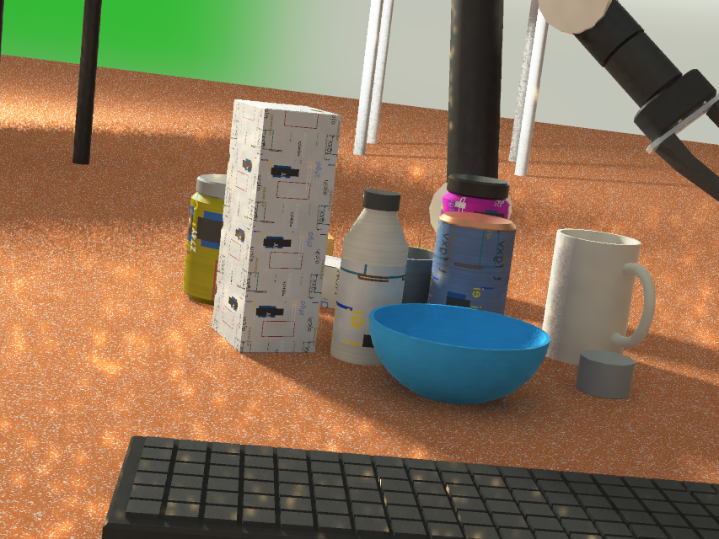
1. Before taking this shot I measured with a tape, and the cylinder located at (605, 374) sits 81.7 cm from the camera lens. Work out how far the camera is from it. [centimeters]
81.7
